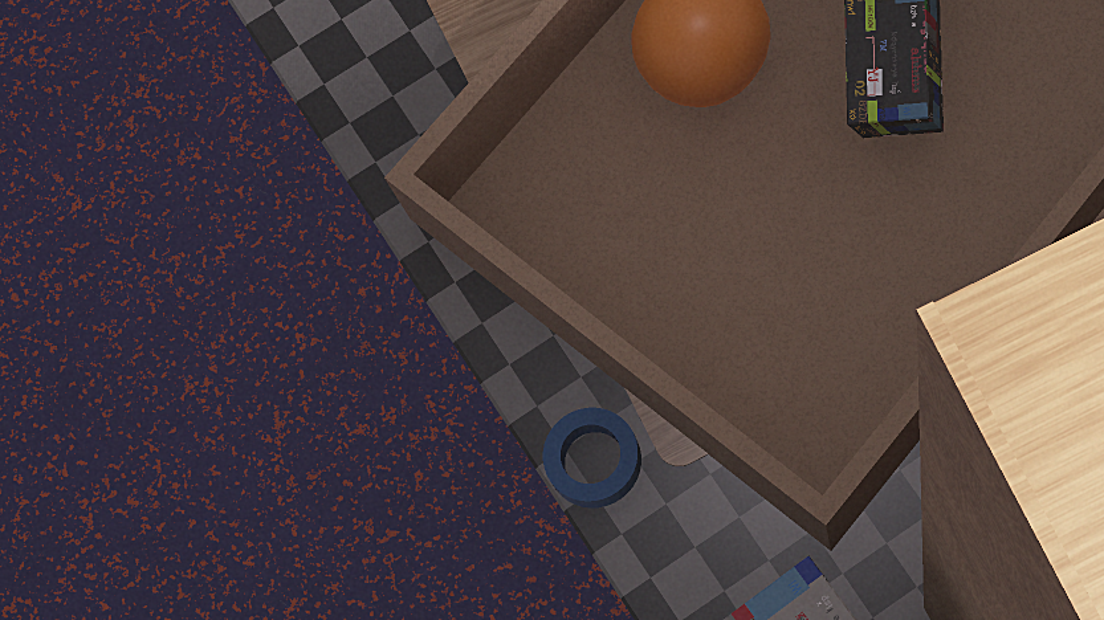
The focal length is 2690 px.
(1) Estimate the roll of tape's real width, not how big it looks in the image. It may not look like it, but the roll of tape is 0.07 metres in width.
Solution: The stated value is 0.07 metres.
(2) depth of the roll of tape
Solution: The camera is 1.9 metres from the roll of tape.
